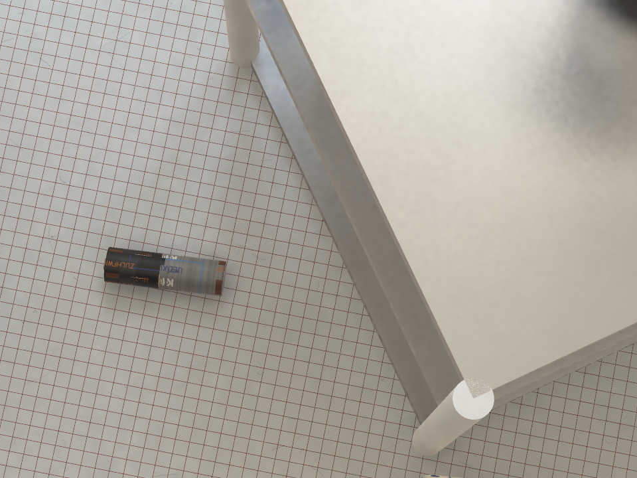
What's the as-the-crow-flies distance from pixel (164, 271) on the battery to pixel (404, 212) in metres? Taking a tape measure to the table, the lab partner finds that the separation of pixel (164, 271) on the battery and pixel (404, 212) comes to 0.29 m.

0.29

